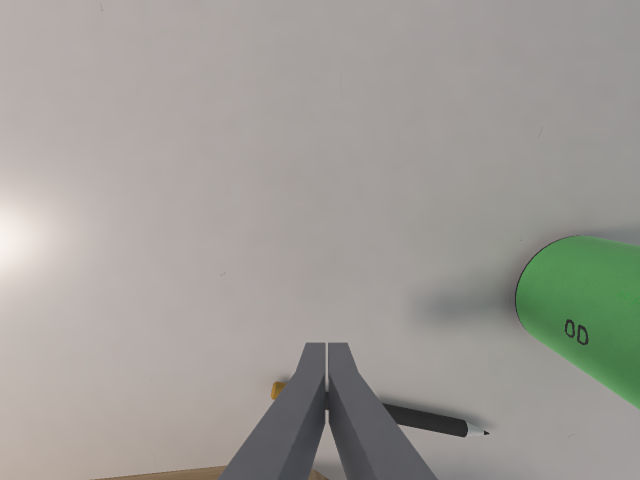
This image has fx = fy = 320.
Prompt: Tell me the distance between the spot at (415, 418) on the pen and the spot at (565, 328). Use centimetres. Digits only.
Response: 7.7

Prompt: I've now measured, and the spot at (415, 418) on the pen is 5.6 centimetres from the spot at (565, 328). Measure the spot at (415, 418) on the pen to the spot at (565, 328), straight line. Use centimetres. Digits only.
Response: 5.6

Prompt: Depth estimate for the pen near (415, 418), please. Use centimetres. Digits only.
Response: 11

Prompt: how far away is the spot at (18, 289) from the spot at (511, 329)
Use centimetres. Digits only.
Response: 16.3

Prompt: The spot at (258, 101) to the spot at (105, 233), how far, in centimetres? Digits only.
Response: 6.2

